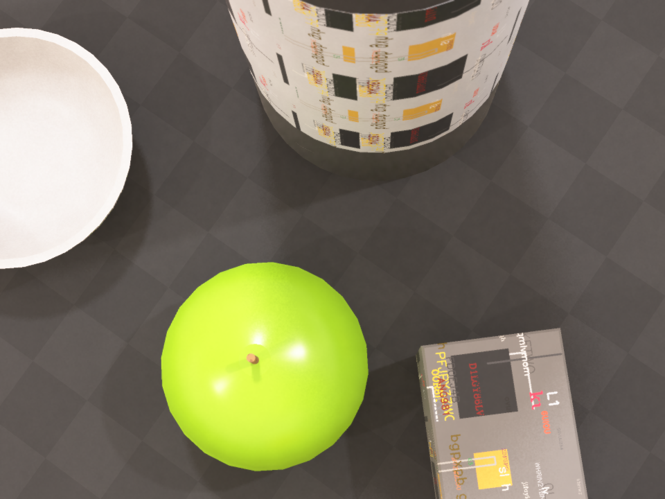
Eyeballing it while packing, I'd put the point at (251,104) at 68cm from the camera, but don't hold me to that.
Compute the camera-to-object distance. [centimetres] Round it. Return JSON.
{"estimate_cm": 38}
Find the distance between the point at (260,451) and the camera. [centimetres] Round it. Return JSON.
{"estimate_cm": 31}
